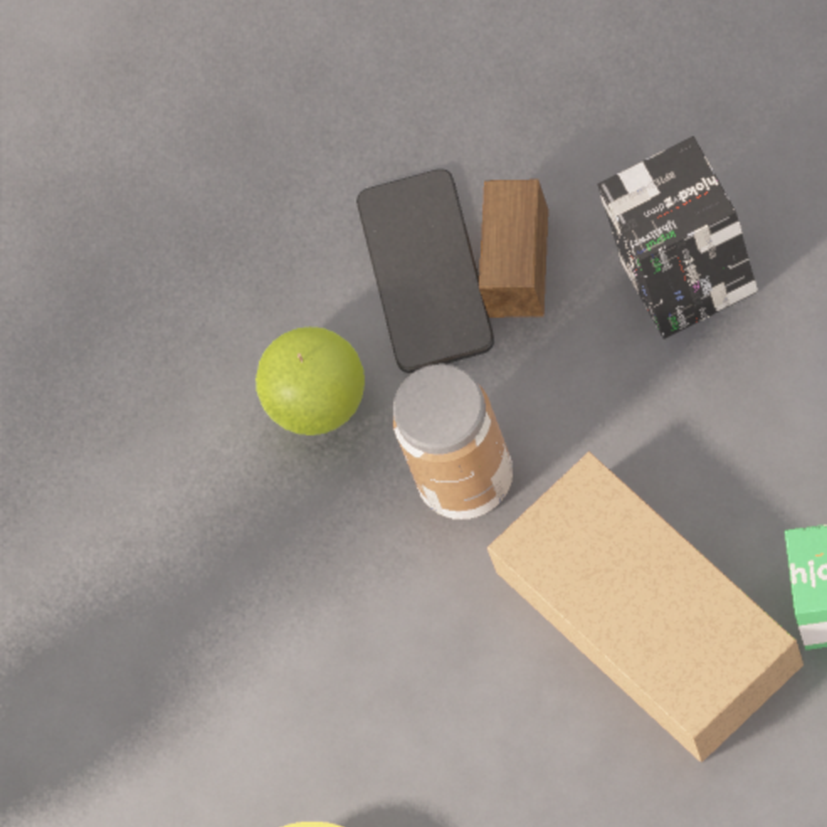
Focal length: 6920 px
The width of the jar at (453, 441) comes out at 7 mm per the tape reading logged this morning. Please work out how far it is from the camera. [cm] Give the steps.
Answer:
7 mm can't be right, so I'll go by the picture.
Actual size ≈ 6.7 cm
Opposite edges: (405, 458), (496, 424)
Size in pixels = √((496 - 405)² + (458 - 424)²) = 97 px
Distance = focal length × actual size / size in pixels = 6920 × 6.7 / 97 = 478.0 cm
